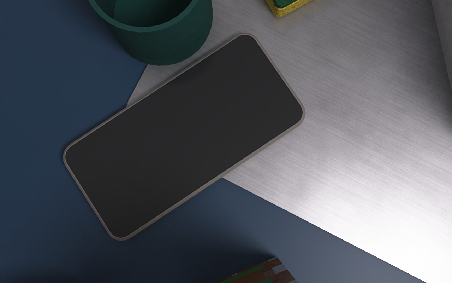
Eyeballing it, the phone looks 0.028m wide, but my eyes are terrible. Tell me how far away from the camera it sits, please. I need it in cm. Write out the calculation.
Real size ≈ 7.4 cm
Opposite edges: (153, 89), (214, 182)
Apparent size = √((214 − 153)² + (182 − 89)²) = 111 px
Focal length ≈ 610 px
Depth = focal length × real size ÷ apparent size = 610 × 7.4 ÷ 111 = 40.7 cm
